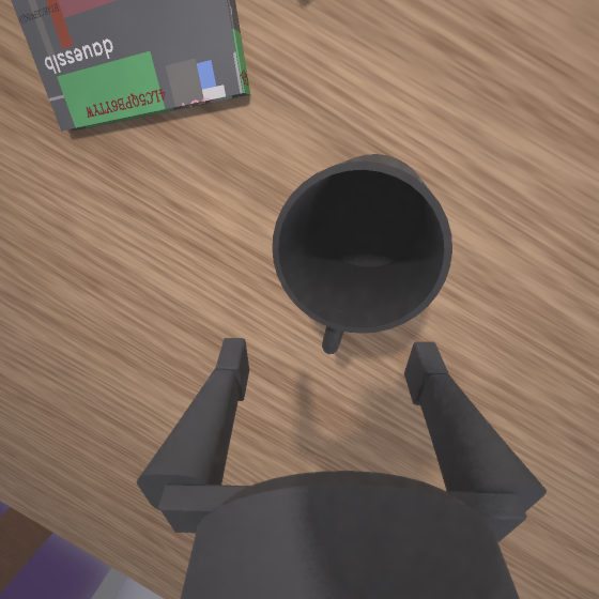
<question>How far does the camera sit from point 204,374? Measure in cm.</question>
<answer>approx. 32.2 centimetres</answer>
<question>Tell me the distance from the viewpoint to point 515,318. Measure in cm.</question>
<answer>approx. 21.9 centimetres</answer>
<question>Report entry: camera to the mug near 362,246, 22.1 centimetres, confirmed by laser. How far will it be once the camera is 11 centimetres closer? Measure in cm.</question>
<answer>11.1 centimetres</answer>
